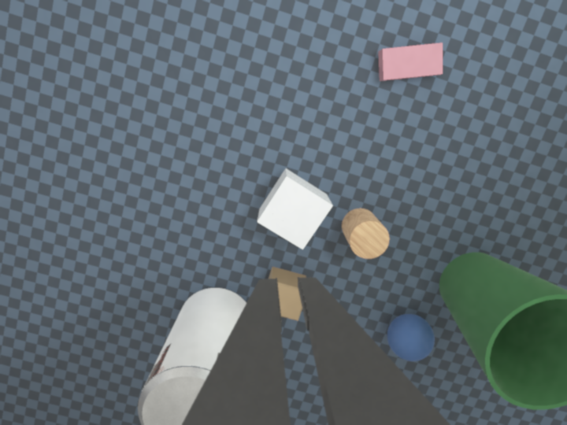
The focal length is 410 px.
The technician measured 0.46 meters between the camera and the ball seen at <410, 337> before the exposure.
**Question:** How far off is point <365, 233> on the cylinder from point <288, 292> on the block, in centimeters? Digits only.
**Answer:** 10.7

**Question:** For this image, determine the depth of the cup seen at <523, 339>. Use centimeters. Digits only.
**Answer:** 43.7

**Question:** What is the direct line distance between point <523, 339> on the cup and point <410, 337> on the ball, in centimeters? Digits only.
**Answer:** 11.6

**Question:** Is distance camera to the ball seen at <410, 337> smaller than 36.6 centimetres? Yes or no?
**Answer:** No

